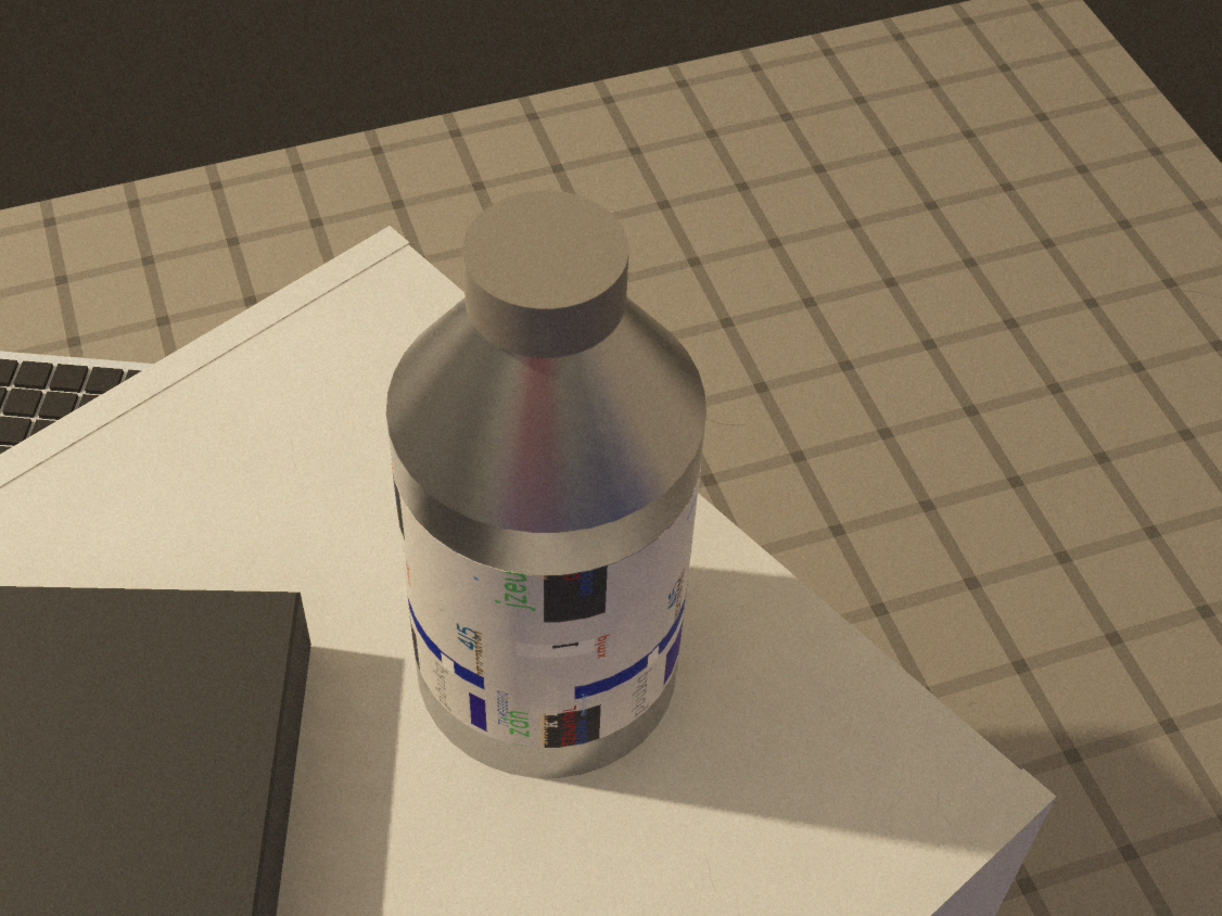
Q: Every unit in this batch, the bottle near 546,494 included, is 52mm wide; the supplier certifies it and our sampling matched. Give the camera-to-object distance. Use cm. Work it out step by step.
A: Real size = 5.2 cm (your figure)
Opposite edges: (391, 468), (696, 500)
Size in pixels = sqrt((696 - 391)^2 + (500 - 468)^2) = 307 px
Focal length: about 1690 px
Depth = focal length * real size / size in pixels = 1690 * 5.2 / 307 = 28.6 cm
